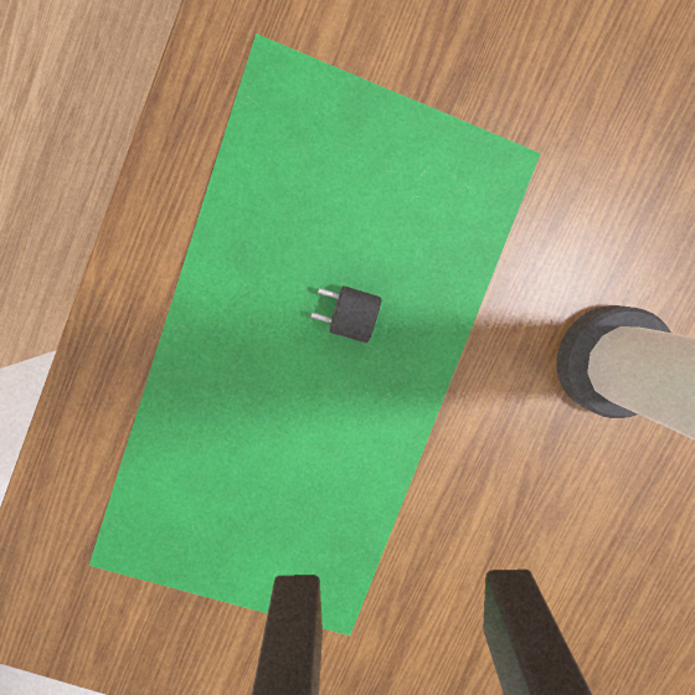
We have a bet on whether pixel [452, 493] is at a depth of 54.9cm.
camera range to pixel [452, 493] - 42.3cm
